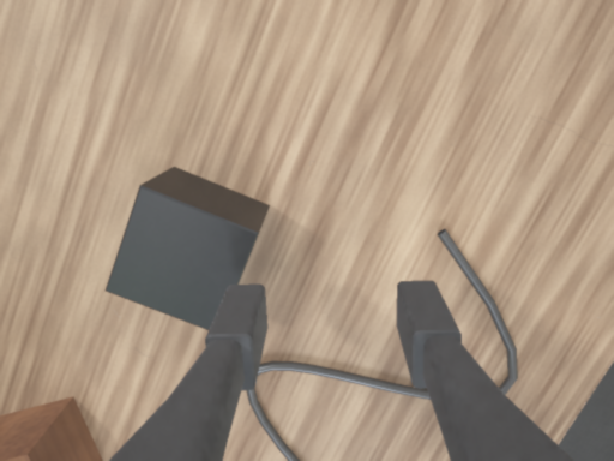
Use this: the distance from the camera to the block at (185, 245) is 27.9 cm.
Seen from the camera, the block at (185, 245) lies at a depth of 27.9 cm.
